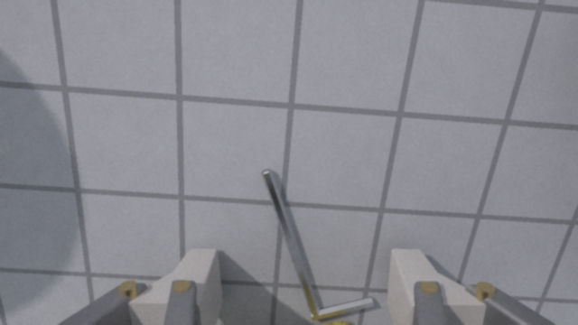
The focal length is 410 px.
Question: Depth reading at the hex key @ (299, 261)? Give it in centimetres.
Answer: 13.4 centimetres.

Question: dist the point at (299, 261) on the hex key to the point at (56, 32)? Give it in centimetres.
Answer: 9.8 centimetres.

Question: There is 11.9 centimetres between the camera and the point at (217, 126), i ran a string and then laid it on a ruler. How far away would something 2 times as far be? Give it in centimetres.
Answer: 23.8 centimetres.

